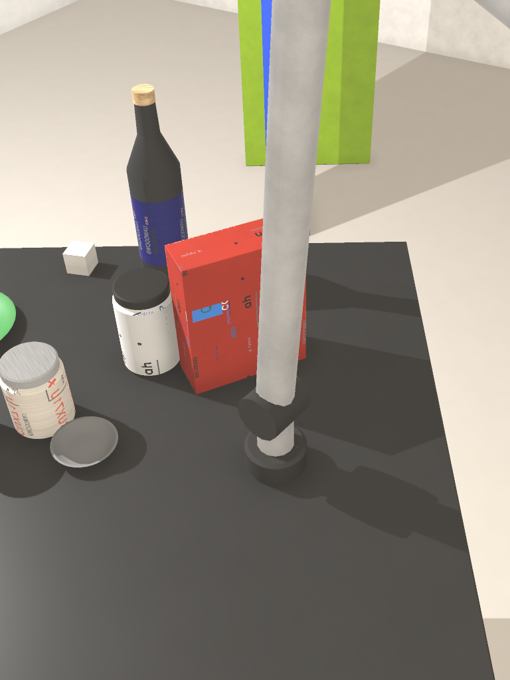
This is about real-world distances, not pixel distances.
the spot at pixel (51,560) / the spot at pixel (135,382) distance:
0.281 metres
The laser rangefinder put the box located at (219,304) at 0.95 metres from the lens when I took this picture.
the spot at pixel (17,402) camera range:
0.932 metres
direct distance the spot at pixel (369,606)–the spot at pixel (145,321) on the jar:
0.424 metres
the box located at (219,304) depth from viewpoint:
0.95 metres
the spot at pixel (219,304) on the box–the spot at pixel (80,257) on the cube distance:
0.346 metres
